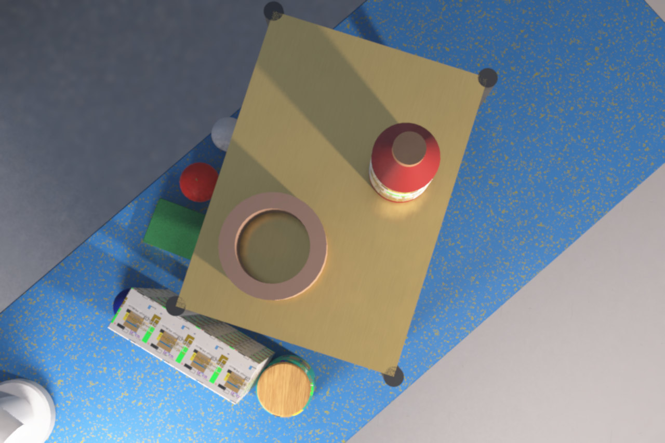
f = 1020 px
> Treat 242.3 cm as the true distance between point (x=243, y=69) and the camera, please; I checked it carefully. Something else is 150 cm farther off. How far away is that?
392.3 cm
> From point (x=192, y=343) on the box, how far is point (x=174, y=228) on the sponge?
31.5 cm
